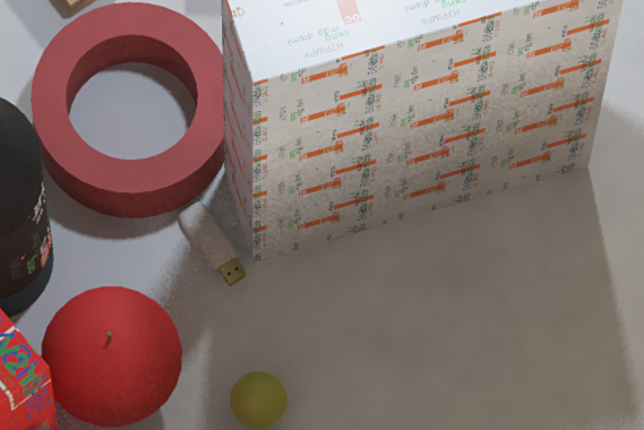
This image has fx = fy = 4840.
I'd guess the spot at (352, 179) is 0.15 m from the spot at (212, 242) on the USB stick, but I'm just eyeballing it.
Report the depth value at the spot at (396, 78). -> 2.56 m
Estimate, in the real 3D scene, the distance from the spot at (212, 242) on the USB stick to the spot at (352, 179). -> 0.12 m
